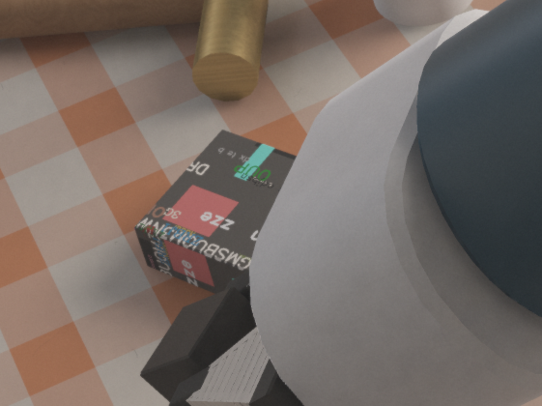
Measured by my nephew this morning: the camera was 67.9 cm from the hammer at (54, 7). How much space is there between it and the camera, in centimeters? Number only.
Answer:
67.9
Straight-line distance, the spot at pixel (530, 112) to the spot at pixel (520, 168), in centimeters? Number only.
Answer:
0.9
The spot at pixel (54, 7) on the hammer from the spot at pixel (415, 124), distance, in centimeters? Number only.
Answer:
38.8
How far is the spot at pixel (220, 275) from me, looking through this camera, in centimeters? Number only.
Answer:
58.2
